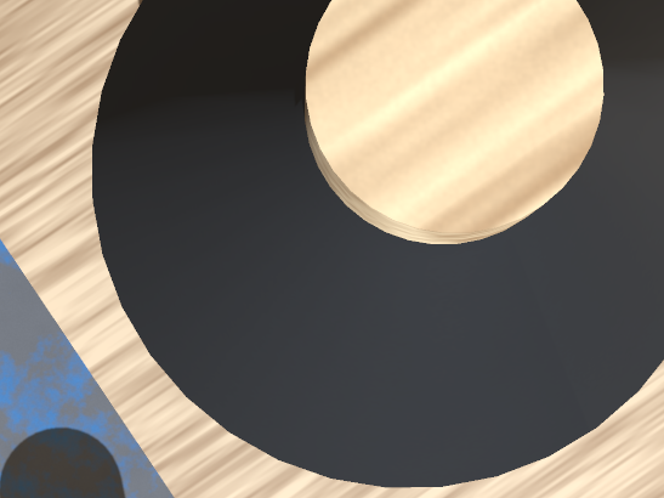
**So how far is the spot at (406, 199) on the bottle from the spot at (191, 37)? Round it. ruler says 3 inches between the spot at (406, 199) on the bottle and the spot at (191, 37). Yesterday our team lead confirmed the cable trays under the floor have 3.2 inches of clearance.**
3 inches

